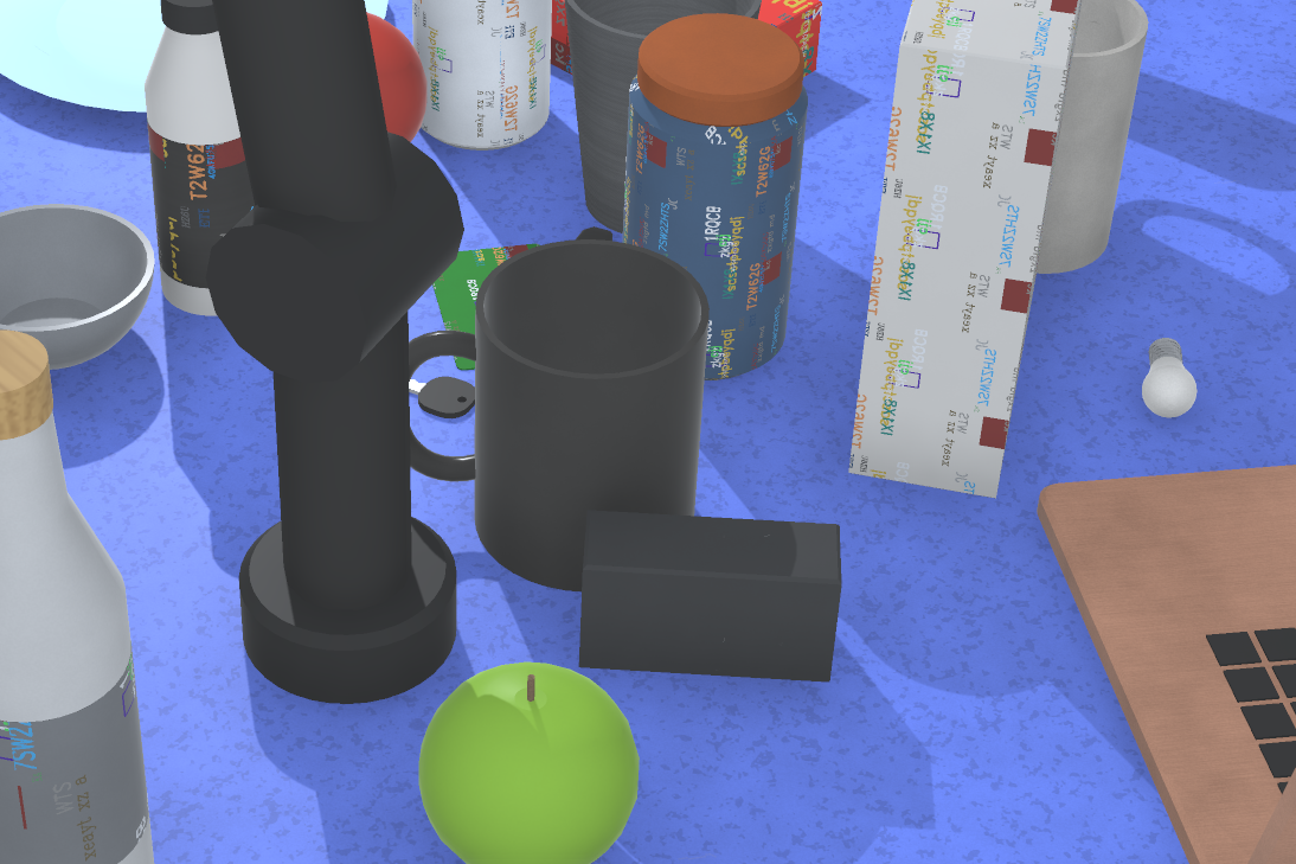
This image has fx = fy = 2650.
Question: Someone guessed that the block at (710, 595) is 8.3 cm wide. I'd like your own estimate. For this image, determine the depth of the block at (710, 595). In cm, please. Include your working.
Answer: True size ~ 6.0 cm
Opposite edges: (706, 675), (715, 517)
Size in the image = sqrt((715 - 706)**2 + (675 - 517)**2) = 158 px
Distance from the camera = focal length * true size / size in the image = 2650 * 6.0 / 158 = 100.6 cm
